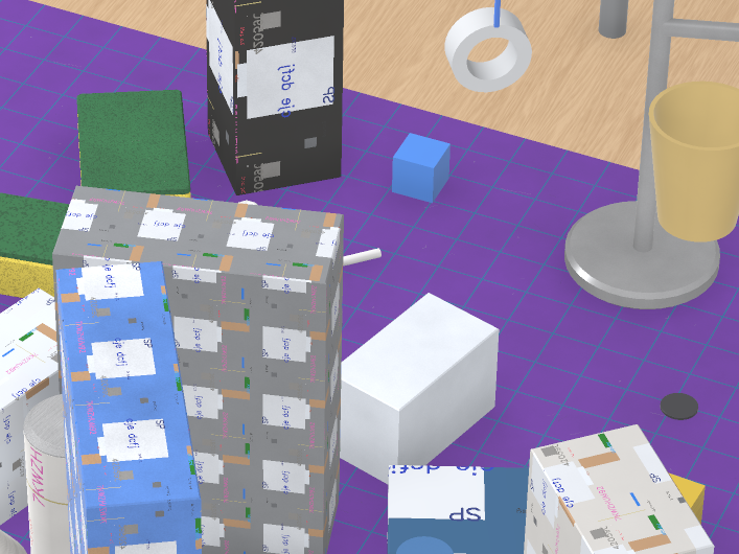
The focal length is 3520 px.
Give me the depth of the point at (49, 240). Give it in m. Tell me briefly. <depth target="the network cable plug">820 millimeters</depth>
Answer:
Measured from the camera, the point at (49, 240) is 2.24 metres away.
